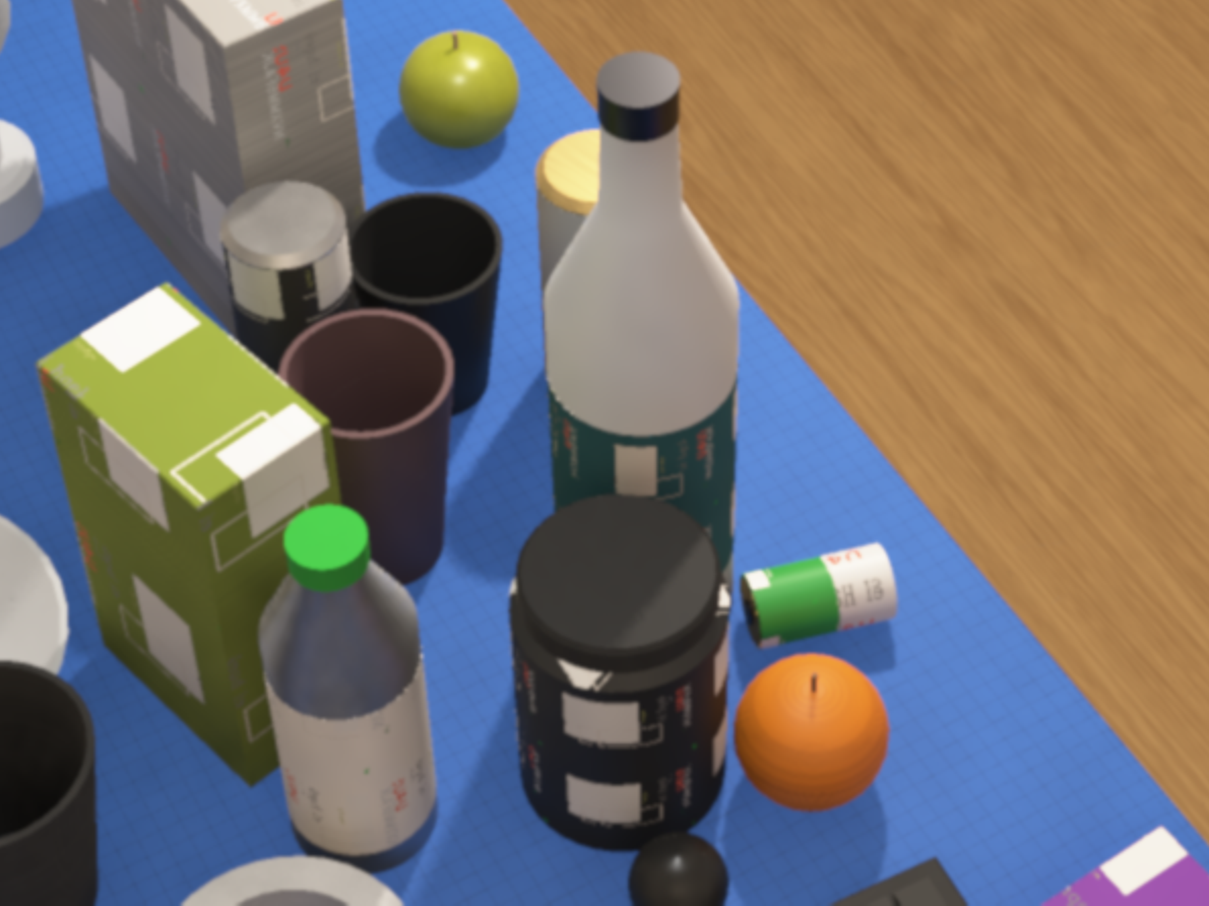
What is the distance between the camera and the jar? Approx. 1059 mm.
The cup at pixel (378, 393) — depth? Approx. 1226 mm.
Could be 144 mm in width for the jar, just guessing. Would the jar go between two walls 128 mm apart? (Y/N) Y.
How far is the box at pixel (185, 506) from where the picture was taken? Approx. 1043 mm.
